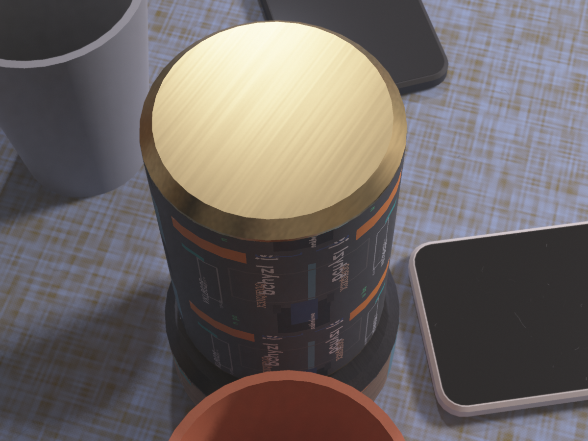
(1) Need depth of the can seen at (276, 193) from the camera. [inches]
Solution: 11 in.
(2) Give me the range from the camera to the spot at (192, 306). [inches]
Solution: 14 in.
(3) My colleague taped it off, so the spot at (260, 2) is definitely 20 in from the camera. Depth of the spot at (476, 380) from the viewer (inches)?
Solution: 16 in.
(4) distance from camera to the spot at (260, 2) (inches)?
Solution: 20 in.
